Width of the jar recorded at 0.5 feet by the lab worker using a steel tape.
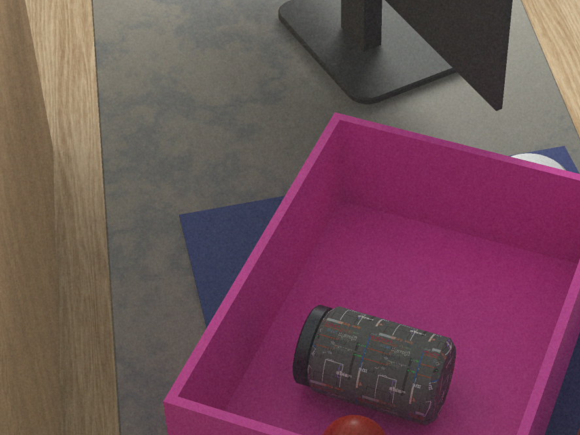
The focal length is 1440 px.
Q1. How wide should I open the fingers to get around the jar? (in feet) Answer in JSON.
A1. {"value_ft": 0.5}

